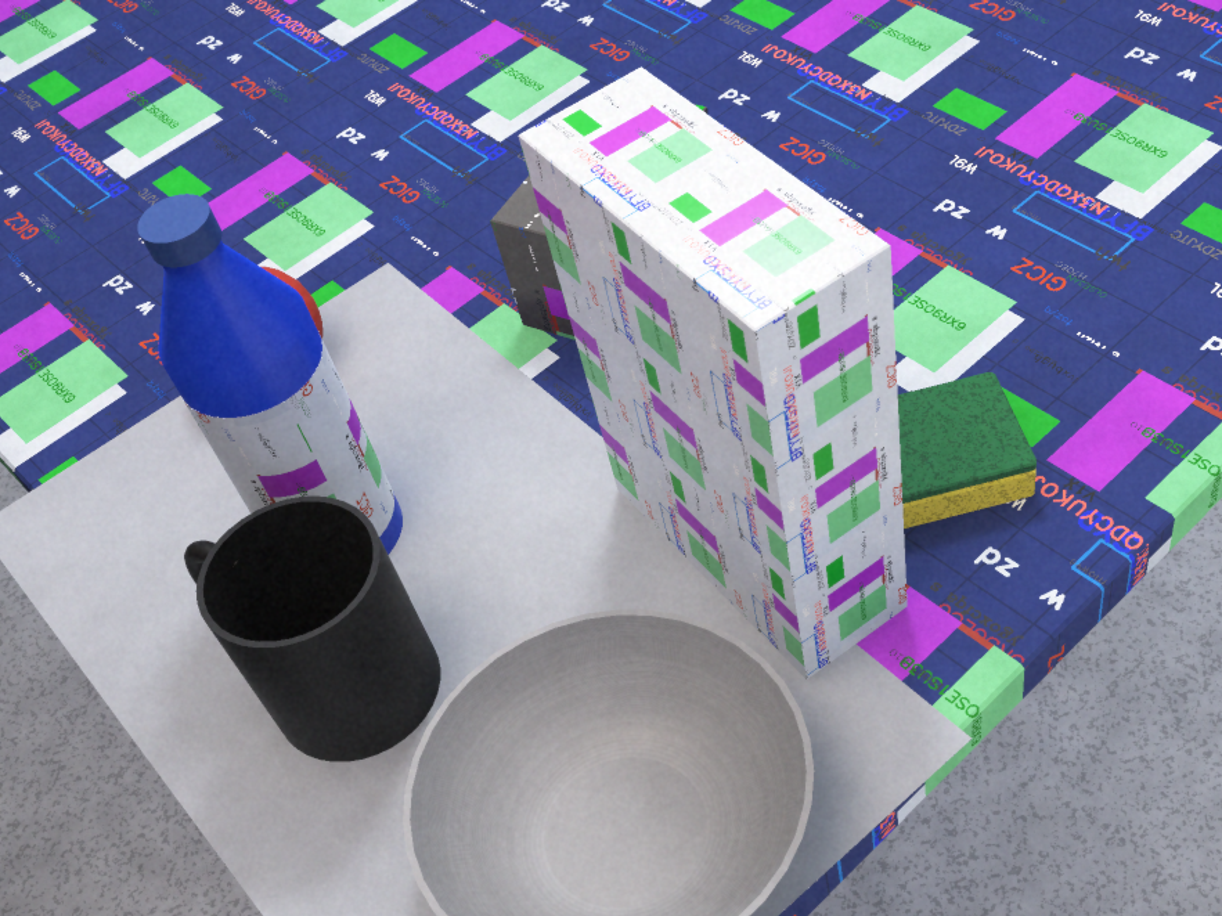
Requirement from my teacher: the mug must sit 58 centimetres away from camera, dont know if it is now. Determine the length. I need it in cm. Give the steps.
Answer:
Distance: about 66.6 cm
Edges: (257, 511), (378, 752)
Size in the image = sqrt((378 - 257)^2 + (752 - 511)^2) = 270 px
Focal length: about 1490 px
Real size = distance * size in the image / focal length = 66.6 * 270 / 1490 = 12.1 cm
